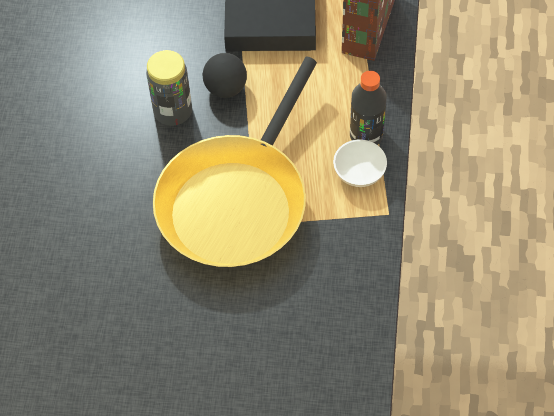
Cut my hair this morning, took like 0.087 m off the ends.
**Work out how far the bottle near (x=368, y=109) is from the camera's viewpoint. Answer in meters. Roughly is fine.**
approx. 2 m

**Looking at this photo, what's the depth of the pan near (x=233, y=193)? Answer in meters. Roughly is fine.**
approx. 2.1 m

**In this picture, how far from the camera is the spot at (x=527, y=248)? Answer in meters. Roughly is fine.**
approx. 3 m

